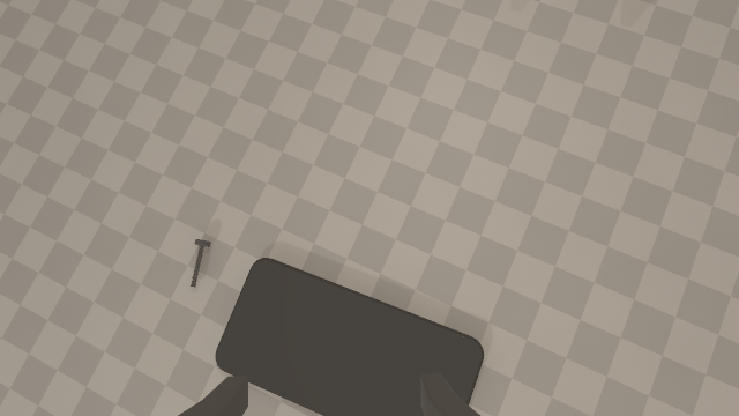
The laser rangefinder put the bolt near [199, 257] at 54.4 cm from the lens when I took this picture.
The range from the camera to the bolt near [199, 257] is 54.4 cm.
